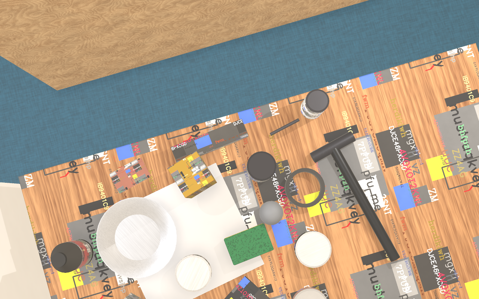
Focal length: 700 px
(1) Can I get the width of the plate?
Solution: Around 0.19 metres, I'd say.
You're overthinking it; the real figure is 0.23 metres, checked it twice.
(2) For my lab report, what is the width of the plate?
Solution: 0.23 metres
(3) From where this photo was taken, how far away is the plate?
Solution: The camera is 2.01 metres from the plate.
